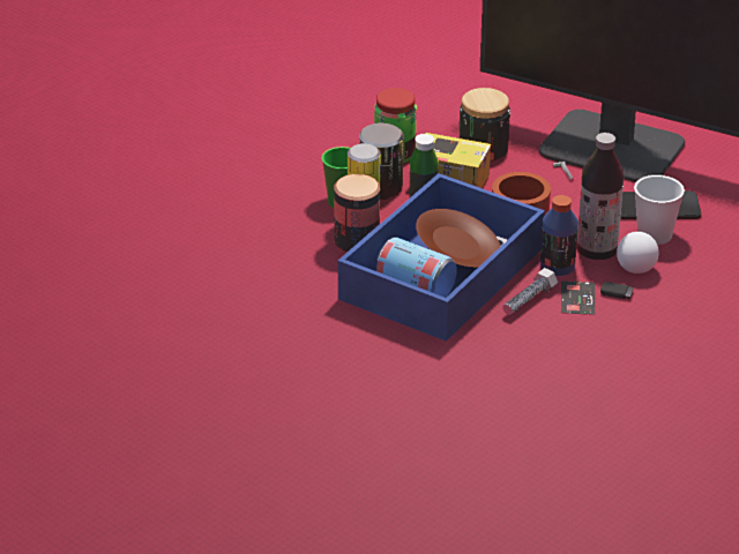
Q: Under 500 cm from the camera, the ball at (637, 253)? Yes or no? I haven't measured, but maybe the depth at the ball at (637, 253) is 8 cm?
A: Yes
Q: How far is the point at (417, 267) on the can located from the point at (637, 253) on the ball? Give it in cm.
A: That's roughly 36 cm.
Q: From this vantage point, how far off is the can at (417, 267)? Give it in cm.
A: Around 368 cm.
